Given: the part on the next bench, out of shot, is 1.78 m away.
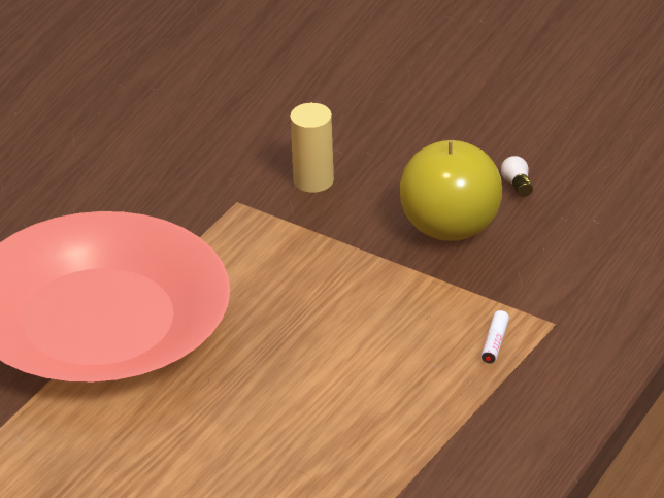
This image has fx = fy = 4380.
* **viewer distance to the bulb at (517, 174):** 3.05 m
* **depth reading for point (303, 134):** 3.04 m
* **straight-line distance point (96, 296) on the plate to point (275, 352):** 0.14 m
